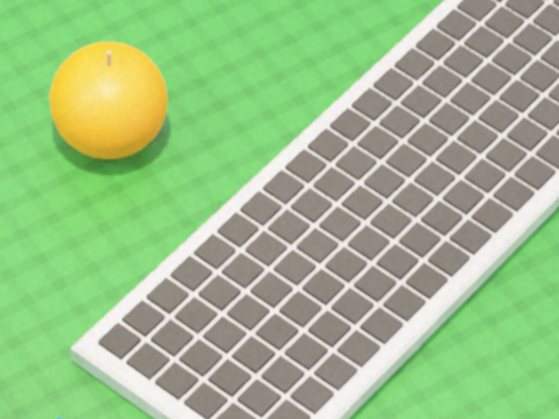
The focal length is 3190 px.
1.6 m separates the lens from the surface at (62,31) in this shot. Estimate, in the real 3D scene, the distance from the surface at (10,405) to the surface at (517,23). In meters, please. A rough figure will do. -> It comes to 0.3 m.
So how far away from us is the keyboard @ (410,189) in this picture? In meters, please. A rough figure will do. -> The depth is 1.5 m.
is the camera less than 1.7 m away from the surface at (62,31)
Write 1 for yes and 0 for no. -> 1
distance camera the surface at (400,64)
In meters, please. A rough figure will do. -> The depth is 1.6 m.
